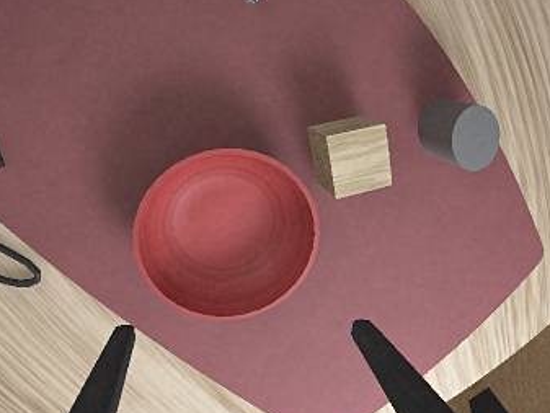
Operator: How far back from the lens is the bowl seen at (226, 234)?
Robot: 10 inches.
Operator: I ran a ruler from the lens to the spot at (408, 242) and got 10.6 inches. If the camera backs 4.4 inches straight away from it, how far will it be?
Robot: 15 inches.
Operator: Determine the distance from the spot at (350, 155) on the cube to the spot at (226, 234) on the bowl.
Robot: 3.5 inches.
